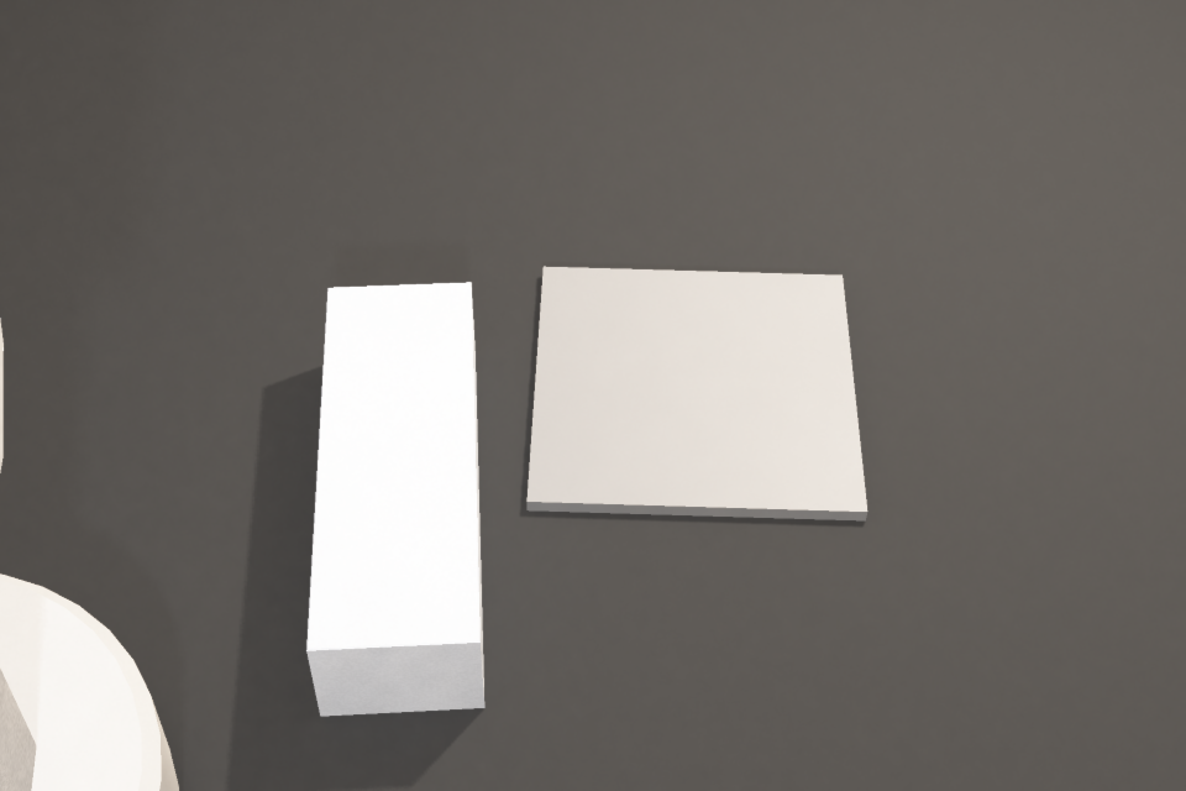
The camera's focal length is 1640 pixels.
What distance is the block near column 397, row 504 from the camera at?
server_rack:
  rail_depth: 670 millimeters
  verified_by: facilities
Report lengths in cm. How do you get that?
Real size ≈ 4.6 cm
Edge pixels: (315, 501), (478, 497)
Size in pixels = sqrt((478 - 315)^2 + (501 - 497)^2) = 163 px
Depth = focal length * real size / size in pixels = 1640 * 4.6 / 163 = 46.3 cm
